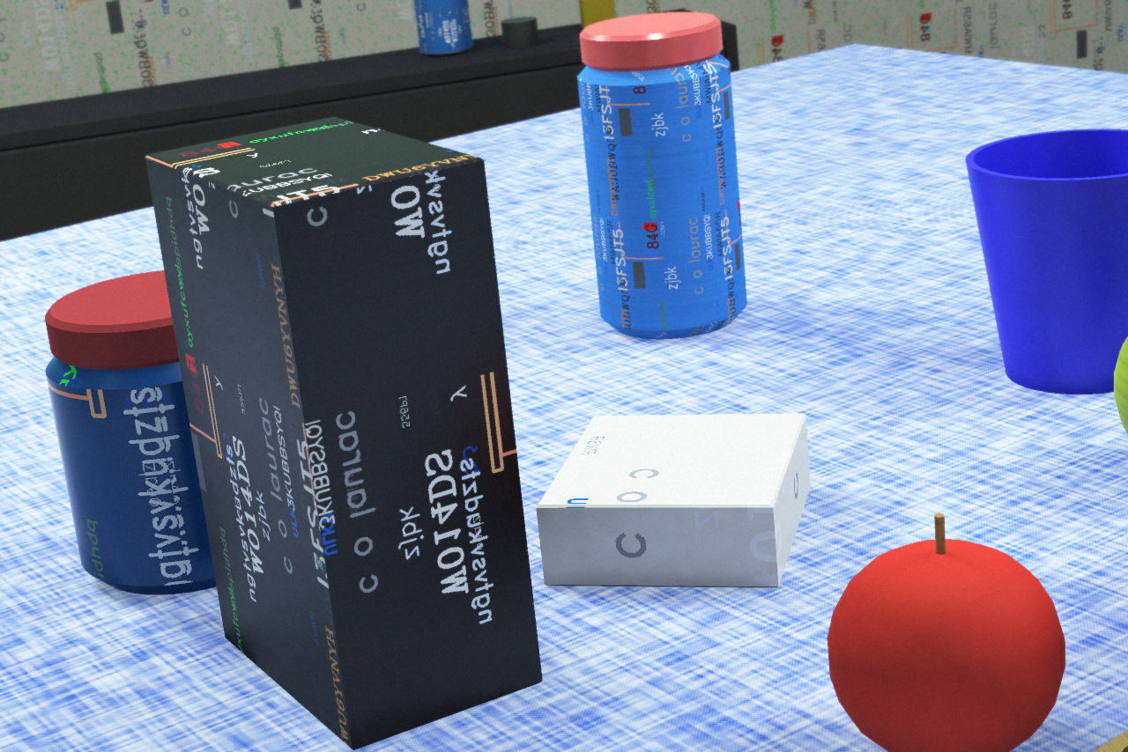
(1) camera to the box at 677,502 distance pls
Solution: Around 63 centimeters.
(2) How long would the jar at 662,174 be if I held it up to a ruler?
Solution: Around 13.9 centimeters long.
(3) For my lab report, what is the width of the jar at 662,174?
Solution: About 6.4 centimeters across.
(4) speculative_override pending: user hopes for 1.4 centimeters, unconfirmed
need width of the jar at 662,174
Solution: I'd say 6.4 centimeters.
